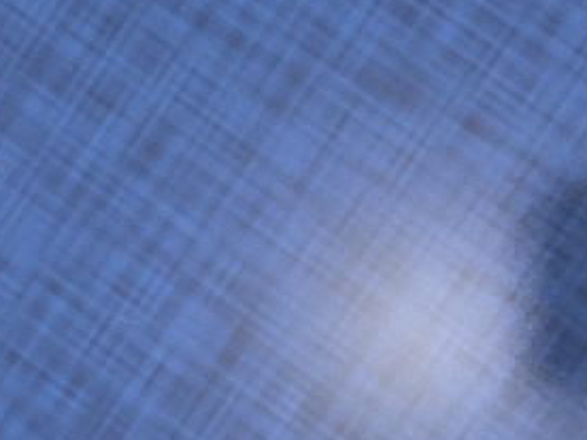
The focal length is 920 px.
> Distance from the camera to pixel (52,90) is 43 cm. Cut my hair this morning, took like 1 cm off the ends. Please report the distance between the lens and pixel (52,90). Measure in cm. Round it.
43
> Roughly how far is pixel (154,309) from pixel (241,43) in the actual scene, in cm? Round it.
12
